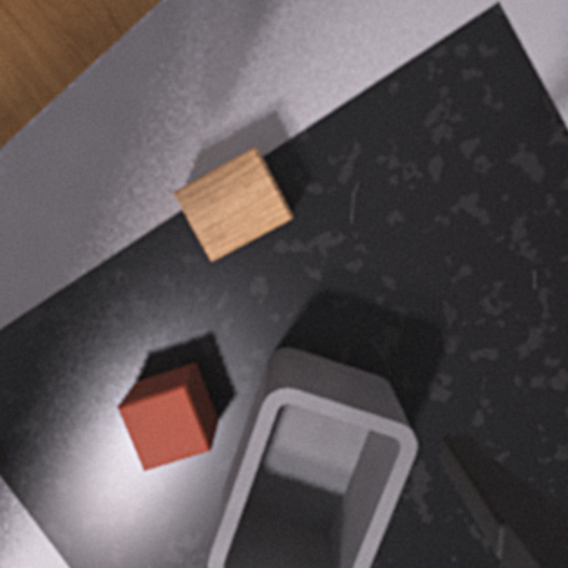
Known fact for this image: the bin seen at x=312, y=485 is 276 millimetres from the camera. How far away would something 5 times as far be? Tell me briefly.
That would be 1380 millimetres.
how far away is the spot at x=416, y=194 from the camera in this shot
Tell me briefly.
It's 254 millimetres away.
